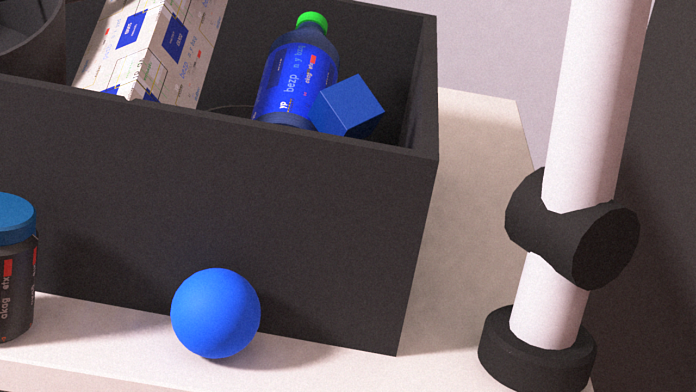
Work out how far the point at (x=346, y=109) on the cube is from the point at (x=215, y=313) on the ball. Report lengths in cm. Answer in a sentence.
It's about 21.4 cm.

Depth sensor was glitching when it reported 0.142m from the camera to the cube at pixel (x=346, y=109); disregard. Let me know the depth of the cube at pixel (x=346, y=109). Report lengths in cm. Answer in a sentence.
The depth is 94.1 cm.

